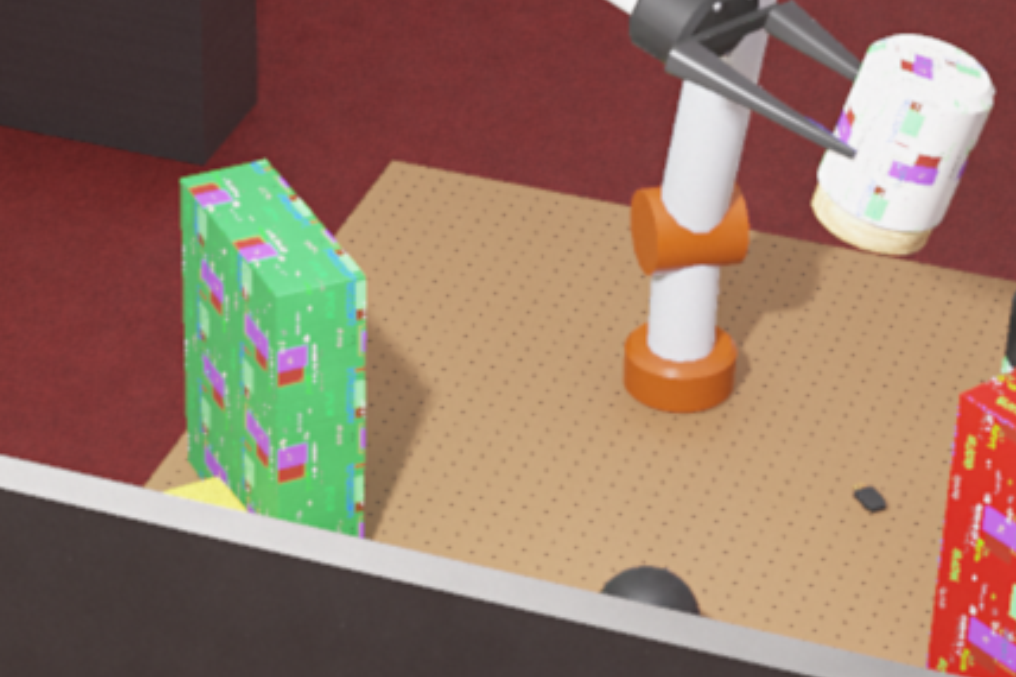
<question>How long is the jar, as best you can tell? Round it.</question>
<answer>12 centimeters</answer>
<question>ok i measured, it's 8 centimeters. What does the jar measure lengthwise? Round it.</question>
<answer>8 centimeters</answer>
